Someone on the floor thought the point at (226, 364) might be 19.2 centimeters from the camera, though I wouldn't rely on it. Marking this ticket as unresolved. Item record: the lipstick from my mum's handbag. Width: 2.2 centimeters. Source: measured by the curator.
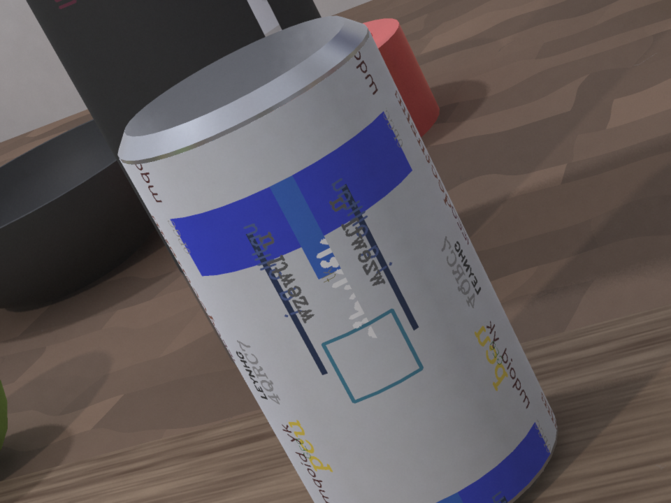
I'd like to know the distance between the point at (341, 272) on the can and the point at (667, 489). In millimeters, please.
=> 90 mm
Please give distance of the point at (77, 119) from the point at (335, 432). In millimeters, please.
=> 882 mm
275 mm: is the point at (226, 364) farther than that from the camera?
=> yes
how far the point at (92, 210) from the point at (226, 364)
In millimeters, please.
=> 163 mm
